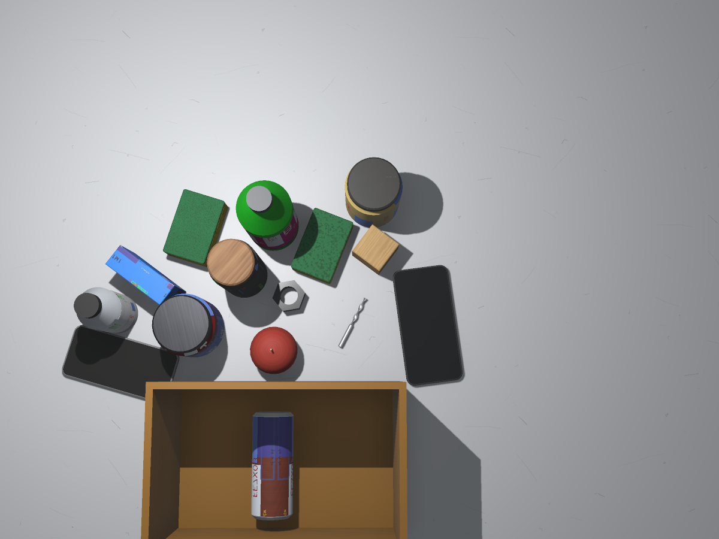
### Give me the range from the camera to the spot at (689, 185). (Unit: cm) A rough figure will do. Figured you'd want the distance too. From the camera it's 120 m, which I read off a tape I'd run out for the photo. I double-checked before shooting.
120 m can't be right. It looks like about 119 centimeters.

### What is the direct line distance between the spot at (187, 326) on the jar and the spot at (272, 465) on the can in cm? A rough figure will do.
21 centimeters

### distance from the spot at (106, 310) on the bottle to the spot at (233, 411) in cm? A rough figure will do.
22 centimeters

